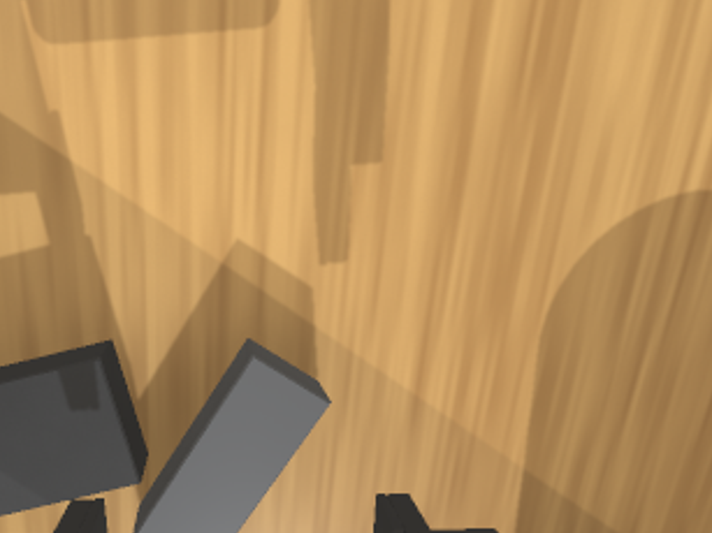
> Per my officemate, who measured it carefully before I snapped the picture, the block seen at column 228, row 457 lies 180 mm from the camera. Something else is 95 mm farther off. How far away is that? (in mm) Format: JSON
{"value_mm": 275}
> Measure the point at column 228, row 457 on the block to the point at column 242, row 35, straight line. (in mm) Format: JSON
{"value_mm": 134}
